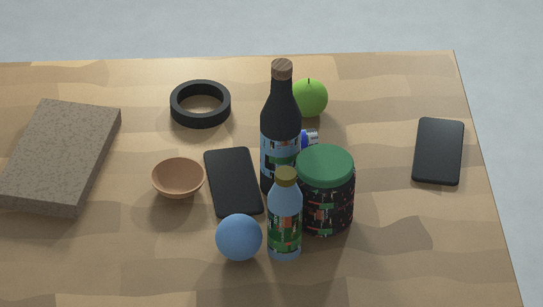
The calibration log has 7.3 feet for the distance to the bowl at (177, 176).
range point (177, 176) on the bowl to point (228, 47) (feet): 5.5
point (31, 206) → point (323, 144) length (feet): 1.7
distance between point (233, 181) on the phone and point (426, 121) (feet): 1.3
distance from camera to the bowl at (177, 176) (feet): 7.3
